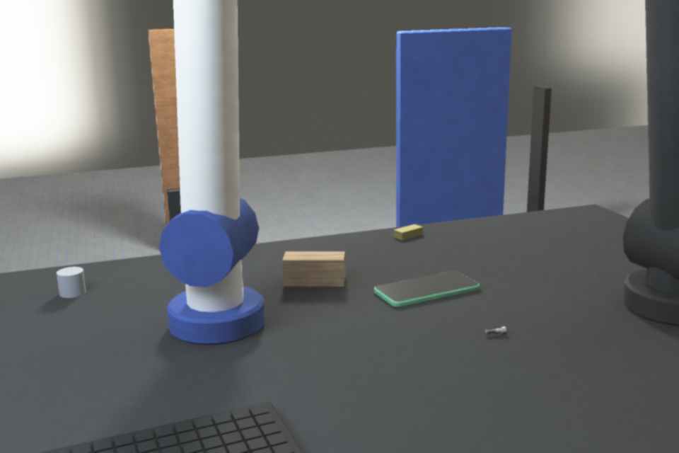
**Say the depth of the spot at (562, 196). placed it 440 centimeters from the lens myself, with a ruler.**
The camera is 440 centimeters from the spot at (562, 196).

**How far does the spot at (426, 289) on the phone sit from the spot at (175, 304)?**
Straight line: 35 centimeters.

